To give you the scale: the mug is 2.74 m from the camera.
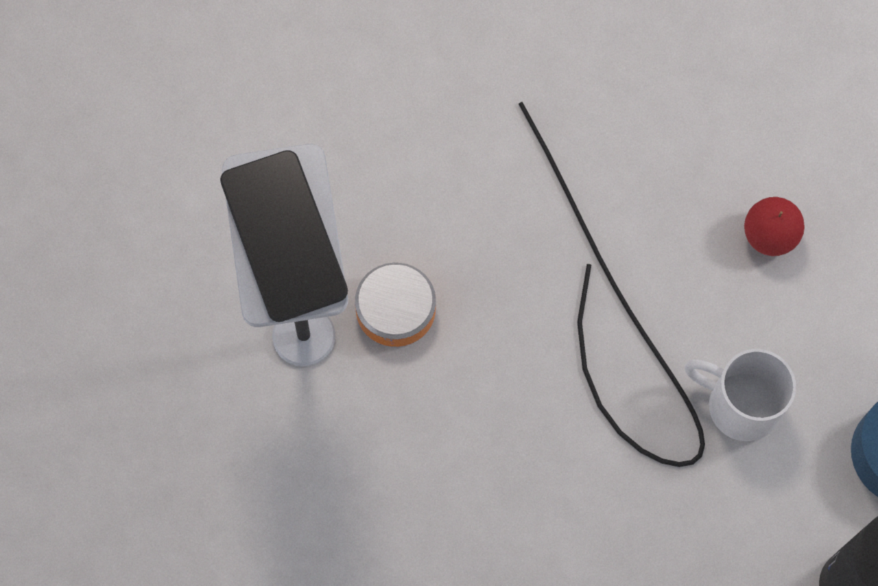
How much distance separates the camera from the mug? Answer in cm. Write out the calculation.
Depth = 274.0 cm, as given
So the depth is 274.0 cm.
